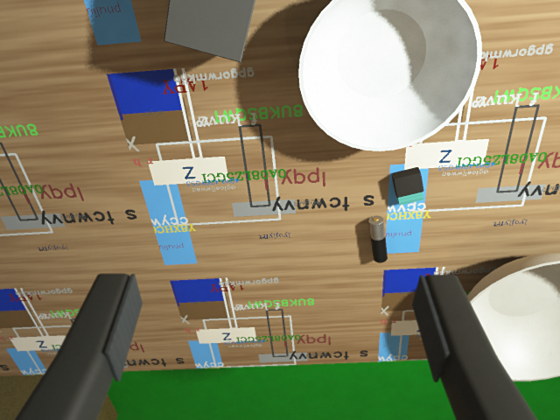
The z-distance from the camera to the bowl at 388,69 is 37 cm.
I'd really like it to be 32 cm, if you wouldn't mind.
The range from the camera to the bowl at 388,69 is 37 cm.
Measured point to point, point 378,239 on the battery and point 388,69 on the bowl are 16.4 cm apart.
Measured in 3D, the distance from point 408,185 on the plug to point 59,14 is 31.5 cm.
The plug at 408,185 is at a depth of 42.6 cm.
